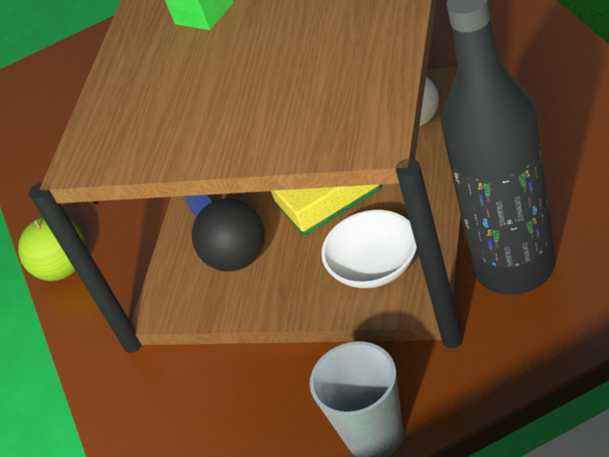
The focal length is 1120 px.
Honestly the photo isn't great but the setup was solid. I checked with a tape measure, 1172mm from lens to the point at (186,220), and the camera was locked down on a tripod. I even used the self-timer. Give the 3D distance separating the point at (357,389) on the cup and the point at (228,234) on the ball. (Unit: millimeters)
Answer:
204
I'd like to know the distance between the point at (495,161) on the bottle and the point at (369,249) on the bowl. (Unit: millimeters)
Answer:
211
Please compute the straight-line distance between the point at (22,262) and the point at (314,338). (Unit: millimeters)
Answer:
331
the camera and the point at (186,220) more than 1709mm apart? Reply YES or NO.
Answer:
NO.
